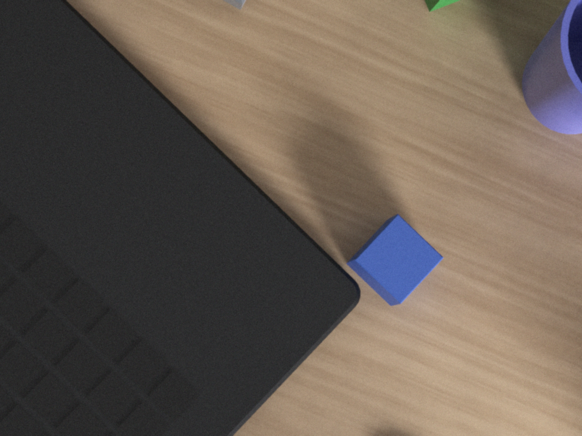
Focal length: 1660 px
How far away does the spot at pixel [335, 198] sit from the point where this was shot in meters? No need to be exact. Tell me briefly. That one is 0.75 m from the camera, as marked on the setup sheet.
Depth: 0.75 m.
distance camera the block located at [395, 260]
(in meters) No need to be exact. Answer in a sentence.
The depth is 0.72 m.
